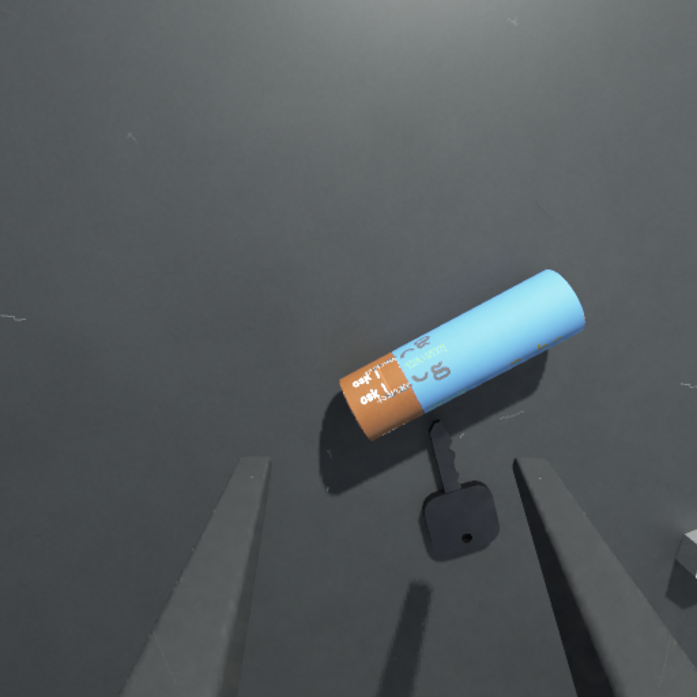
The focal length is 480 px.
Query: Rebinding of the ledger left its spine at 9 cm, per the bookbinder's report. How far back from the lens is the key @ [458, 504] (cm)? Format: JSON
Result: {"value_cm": 16.6}
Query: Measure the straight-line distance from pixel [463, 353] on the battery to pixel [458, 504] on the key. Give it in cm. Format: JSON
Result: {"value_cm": 6.2}
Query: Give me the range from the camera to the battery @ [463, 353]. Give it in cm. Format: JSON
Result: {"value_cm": 13.5}
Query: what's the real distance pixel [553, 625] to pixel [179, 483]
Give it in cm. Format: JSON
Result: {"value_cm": 15.3}
